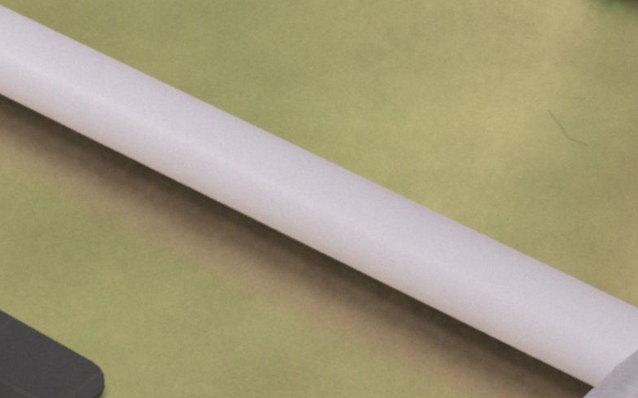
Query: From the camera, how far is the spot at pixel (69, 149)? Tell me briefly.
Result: 922 mm from the camera.
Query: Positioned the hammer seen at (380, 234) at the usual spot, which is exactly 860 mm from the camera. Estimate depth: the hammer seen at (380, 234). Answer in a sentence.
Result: That's 860 mm.
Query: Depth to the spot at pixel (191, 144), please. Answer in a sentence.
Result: The camera is 893 mm from the spot at pixel (191, 144).
